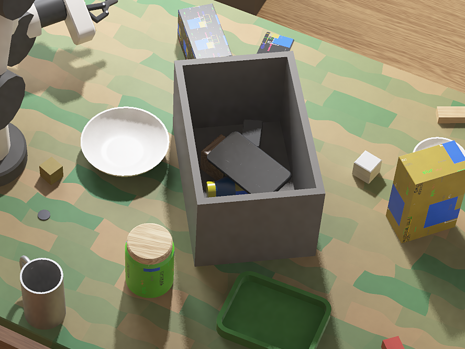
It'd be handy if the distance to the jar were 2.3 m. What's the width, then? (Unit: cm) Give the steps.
Depth ≈ 231.6 cm
Edge pixels: (125, 260), (173, 260)
Size in the image = 173 - 125 = 48 px
Focal length ≈ 1480 px
Real size = depth · size in the image / focal length = 231.6 · 48 / 1480 = 7.5 cm
